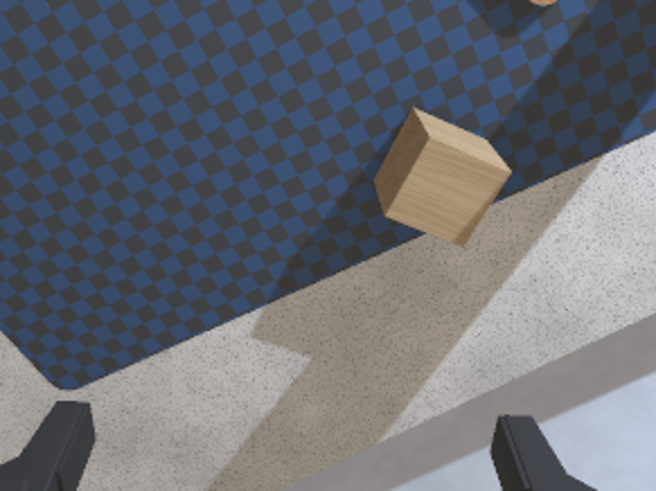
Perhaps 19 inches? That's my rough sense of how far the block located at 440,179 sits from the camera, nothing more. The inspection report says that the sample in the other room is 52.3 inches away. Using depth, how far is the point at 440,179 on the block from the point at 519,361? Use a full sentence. The segment joining the point at 440,179 on the block and the point at 519,361 has a length of 7.7 inches.
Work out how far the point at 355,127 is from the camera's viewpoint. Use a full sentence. The camera is separated from the point at 355,127 by 15.2 inches.
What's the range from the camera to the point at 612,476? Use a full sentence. Relative to the camera, the point at 612,476 sits at a depth of 24.7 inches.
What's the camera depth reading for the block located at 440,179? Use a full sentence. Seen from the camera, the block located at 440,179 lies at a depth of 13.8 inches.
